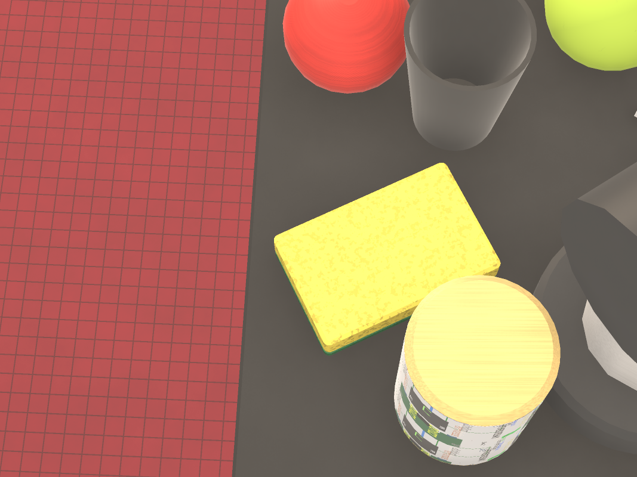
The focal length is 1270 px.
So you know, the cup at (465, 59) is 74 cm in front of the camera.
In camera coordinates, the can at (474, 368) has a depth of 59 cm.
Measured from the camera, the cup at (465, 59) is 74 cm away.
